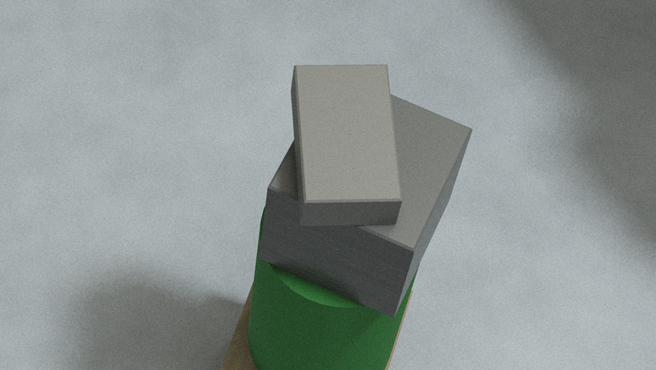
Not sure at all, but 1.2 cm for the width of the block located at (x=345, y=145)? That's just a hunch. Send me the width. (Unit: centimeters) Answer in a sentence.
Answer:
It's about 2.5 cm across.
